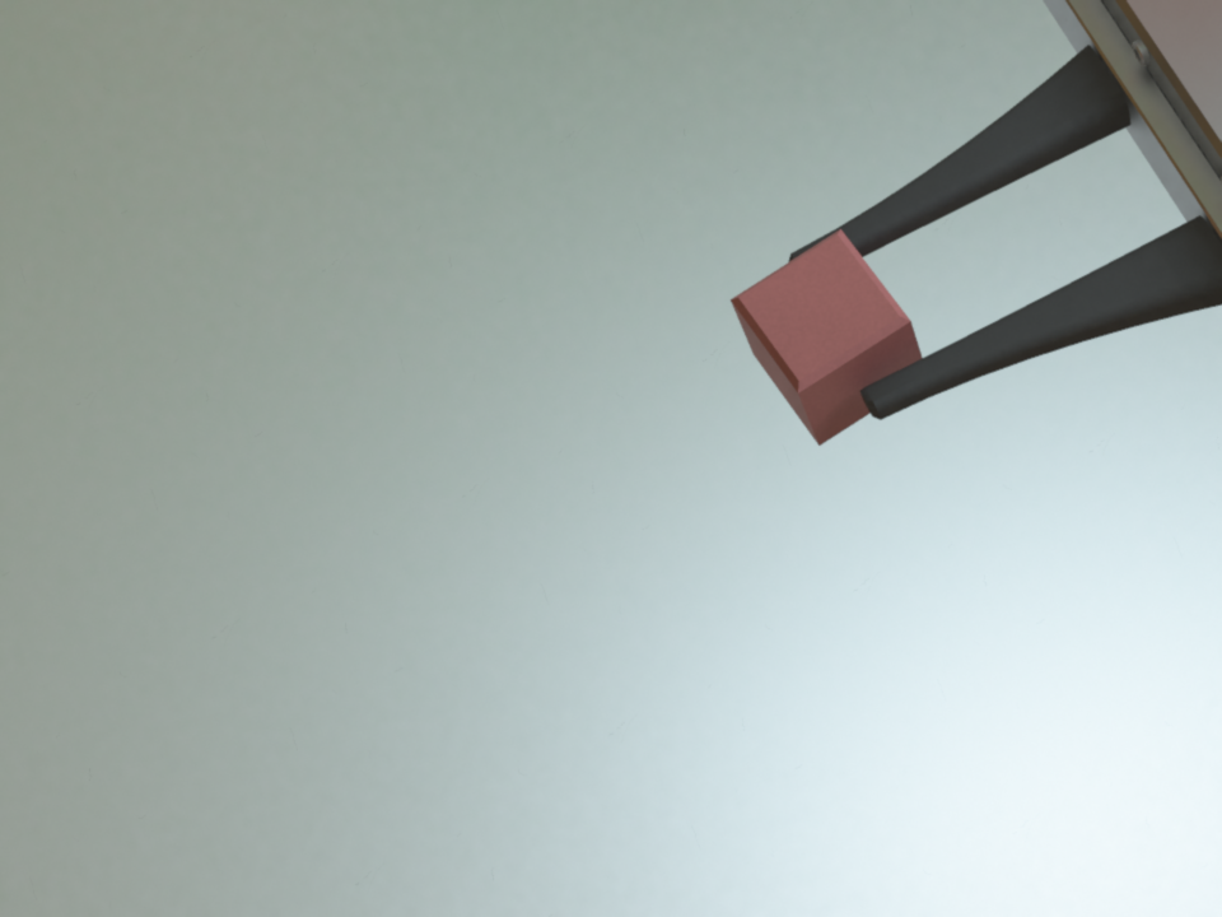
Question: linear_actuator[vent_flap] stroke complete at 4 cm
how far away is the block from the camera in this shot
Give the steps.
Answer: Real size ≈ 2.8 cm
Edges: (770, 377), (888, 293)
Size in pixels = √((888 − 770)² + (377 − 293)²) = 145 px
Focal length ≈ 2850 px
Distance from the camera = focal length × real size ÷ size in pixels = 2850 × 2.8 ÷ 145 = 55.0 cm
